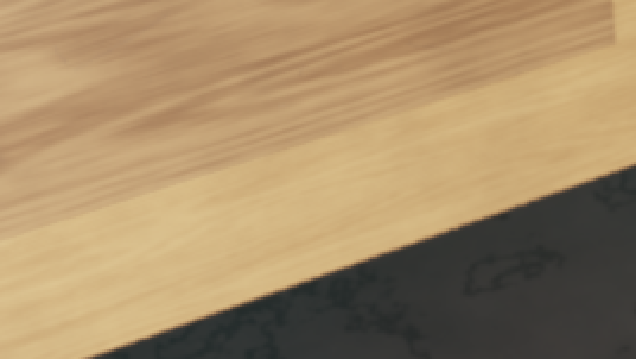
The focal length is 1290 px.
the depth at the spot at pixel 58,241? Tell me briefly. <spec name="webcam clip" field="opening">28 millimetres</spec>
The spot at pixel 58,241 is at a depth of 562 millimetres.
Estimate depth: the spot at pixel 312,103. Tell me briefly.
The camera is separated from the spot at pixel 312,103 by 565 millimetres.
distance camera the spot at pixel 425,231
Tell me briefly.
The camera is separated from the spot at pixel 425,231 by 613 millimetres.
